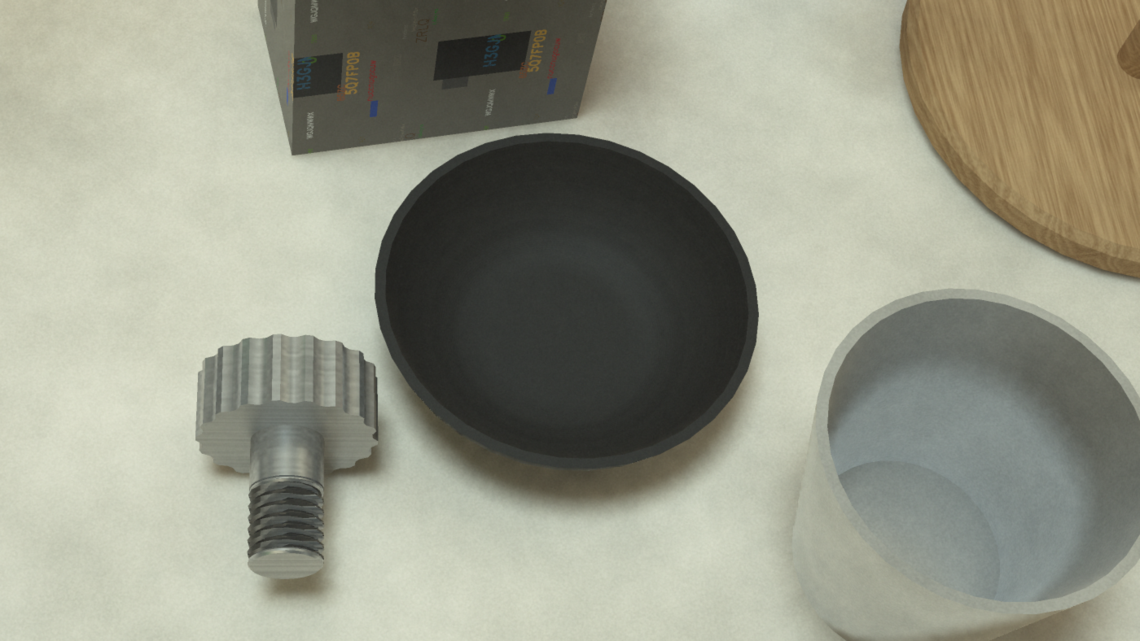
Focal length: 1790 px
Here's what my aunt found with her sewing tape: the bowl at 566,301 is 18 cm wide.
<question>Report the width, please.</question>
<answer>18 cm</answer>
